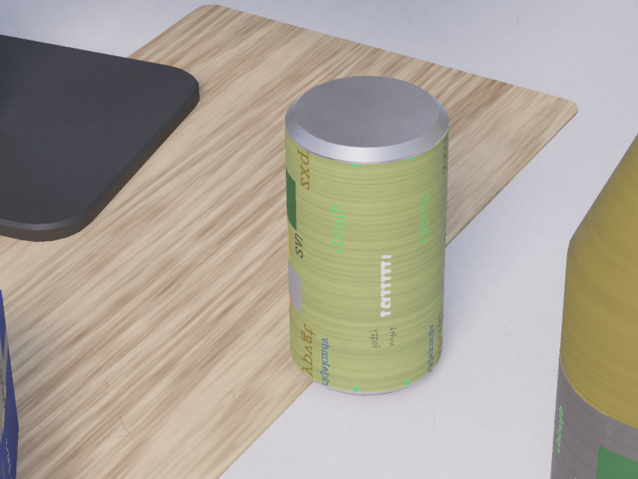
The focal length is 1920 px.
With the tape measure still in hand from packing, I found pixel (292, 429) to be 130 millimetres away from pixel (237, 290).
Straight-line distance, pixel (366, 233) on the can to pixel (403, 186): 31 millimetres.
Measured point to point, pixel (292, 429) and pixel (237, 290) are 130 millimetres apart.
